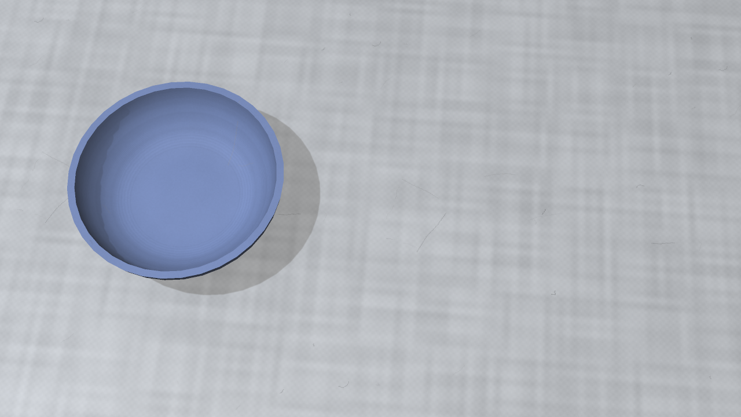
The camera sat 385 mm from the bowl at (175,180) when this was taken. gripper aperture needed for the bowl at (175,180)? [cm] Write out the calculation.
Distance = 38.5 cm (your figure)
Edge pixels: (68, 180), (283, 180)
Span in pixels = 283 - 68 = 215 px
Focal length ≈ 930 px
Real span = distance · span in pixels / focal length = 38.5 · 215 / 930 = 8.9 cm
